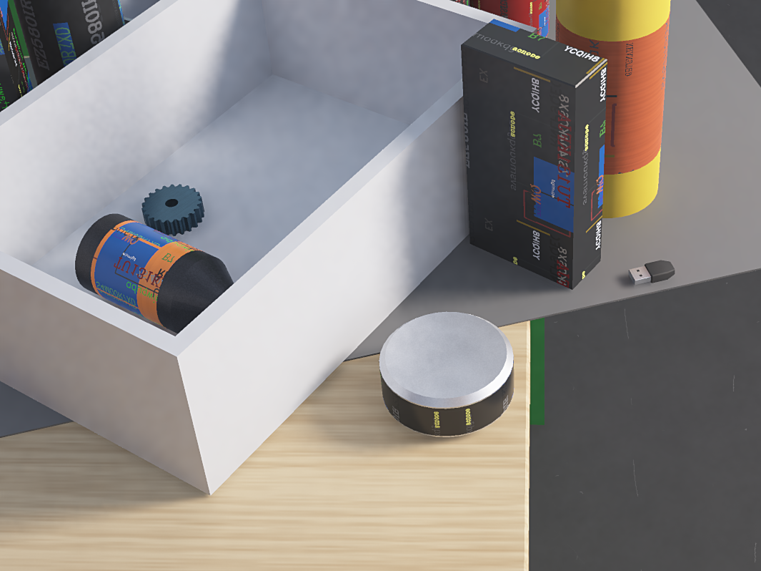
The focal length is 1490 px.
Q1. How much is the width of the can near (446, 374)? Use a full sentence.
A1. Measured across, the can near (446, 374) comes to 8.3 cm.

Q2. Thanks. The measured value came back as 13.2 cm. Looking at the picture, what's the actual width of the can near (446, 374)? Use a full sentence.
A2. The width of the can near (446, 374) is 13.2 cm.

